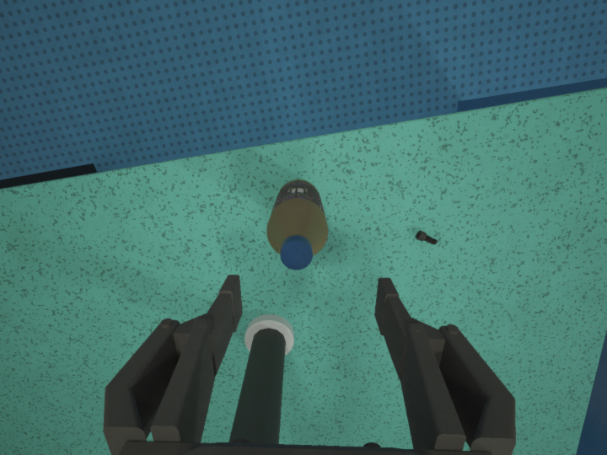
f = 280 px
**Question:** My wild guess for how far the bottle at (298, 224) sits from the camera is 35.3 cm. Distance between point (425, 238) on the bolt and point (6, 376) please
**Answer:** Around 84.4 cm.

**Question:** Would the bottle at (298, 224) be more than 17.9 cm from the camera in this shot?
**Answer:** Yes.

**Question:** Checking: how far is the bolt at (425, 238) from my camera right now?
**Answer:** Around 45.2 cm.

